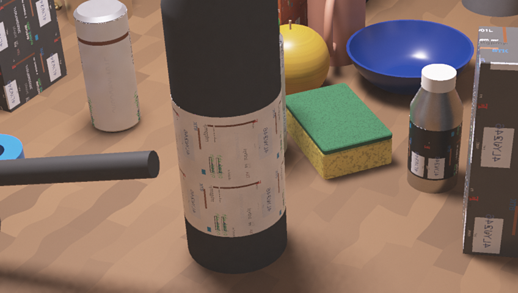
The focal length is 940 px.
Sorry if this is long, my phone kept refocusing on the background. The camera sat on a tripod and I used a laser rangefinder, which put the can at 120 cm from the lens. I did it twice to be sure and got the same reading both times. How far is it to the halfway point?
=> 60 cm
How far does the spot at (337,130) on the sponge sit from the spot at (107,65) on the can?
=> Approx. 30 cm
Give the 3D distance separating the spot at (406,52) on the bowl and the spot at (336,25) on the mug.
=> Approx. 12 cm
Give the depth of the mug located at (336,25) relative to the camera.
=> Approx. 135 cm
